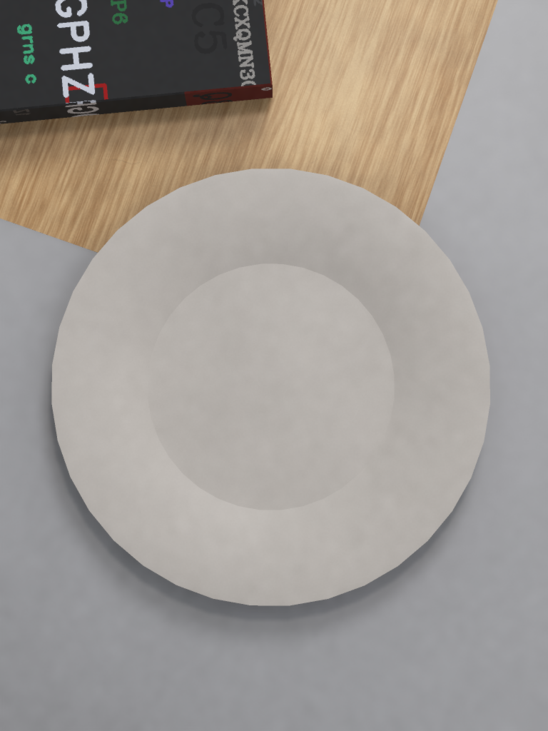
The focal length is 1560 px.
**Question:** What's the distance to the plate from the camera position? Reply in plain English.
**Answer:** About 29 inches.

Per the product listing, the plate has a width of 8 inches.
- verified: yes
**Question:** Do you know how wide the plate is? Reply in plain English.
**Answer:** Using the given value, 8 inches.

